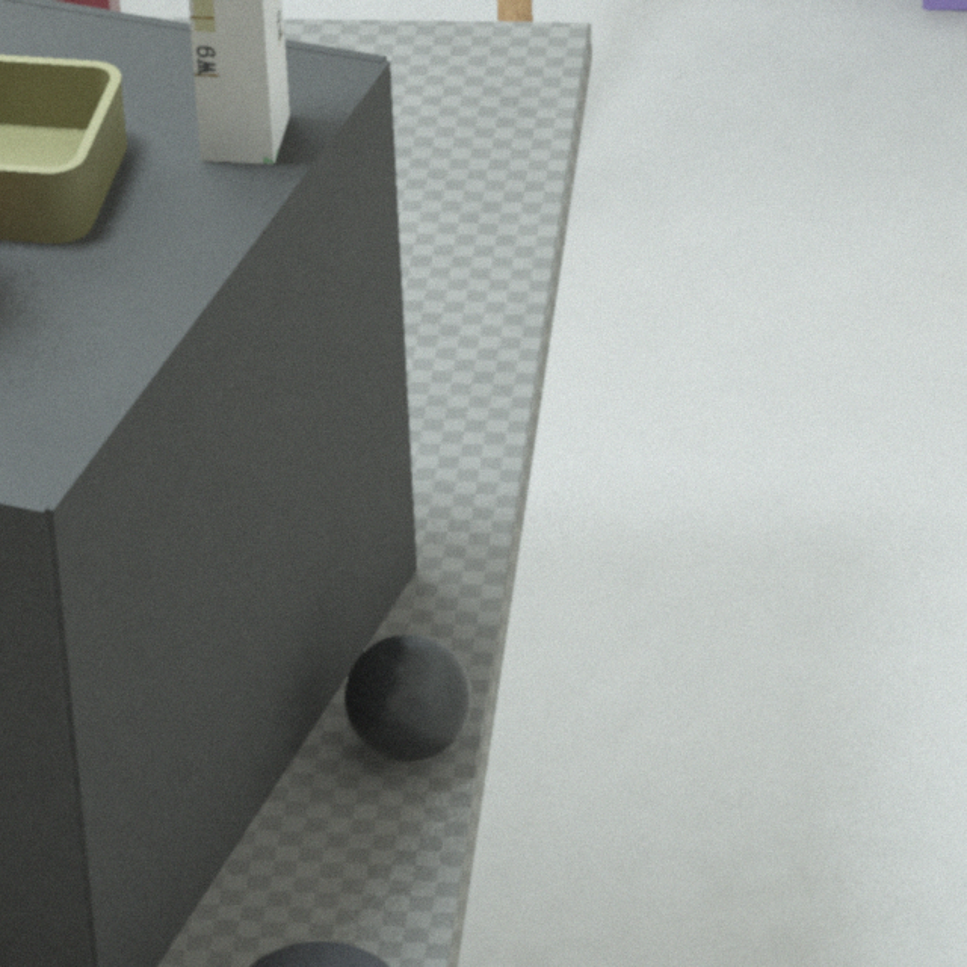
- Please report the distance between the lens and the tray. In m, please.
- ~2.8 meters
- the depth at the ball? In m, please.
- ~2.86 meters
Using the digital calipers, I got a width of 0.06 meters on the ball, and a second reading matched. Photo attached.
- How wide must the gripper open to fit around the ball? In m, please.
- 0.06 meters
